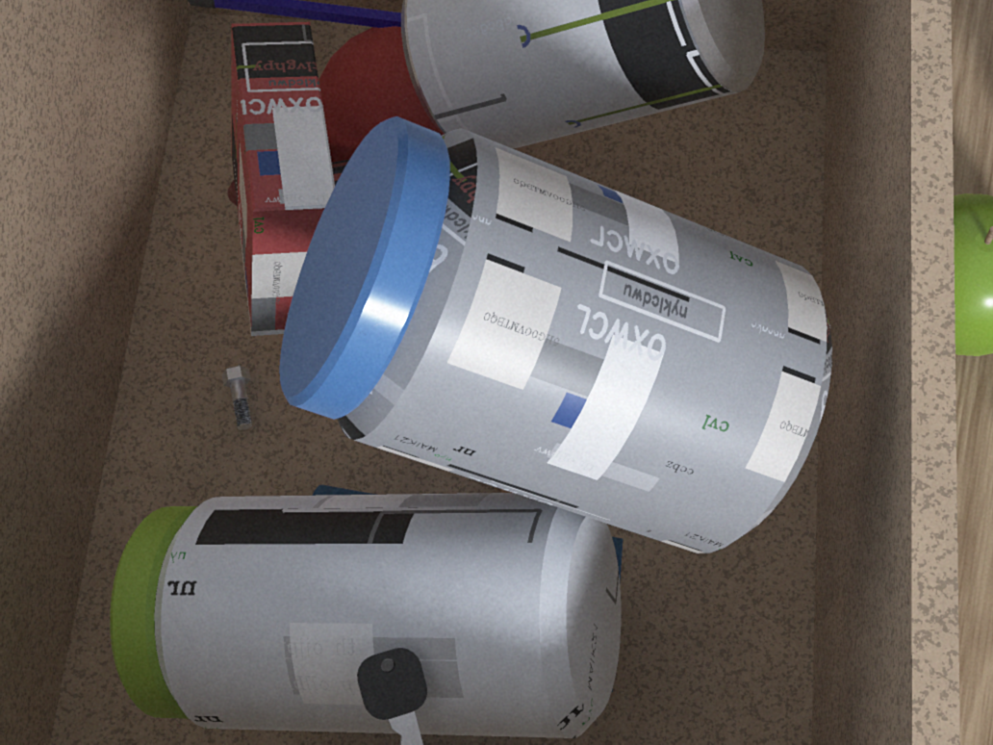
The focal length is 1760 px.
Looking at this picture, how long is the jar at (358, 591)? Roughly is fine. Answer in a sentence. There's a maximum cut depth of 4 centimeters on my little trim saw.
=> The true length of the jar at (358, 591), not its pixel size, is 15 centimeters.
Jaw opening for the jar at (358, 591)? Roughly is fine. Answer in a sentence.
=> The true width of the jar at (358, 591) is 7 centimeters.
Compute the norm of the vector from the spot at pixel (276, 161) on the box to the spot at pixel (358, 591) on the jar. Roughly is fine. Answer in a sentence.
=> Measured point to point, the spot at pixel (276, 161) on the box and the spot at pixel (358, 591) on the jar are 16 centimeters apart.
